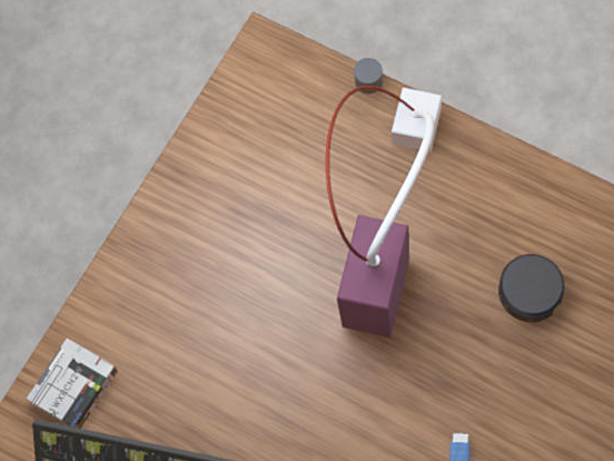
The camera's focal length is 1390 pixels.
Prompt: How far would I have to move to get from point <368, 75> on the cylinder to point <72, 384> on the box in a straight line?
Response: About 0.57 meters

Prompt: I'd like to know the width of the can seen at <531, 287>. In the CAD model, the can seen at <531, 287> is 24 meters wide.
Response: About 0.08 meters, going by the photo. Is 24 meters a typo?

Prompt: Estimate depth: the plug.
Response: About 1.74 meters

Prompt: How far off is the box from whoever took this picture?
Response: About 1.76 meters

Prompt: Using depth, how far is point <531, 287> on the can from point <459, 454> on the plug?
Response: About 0.23 meters

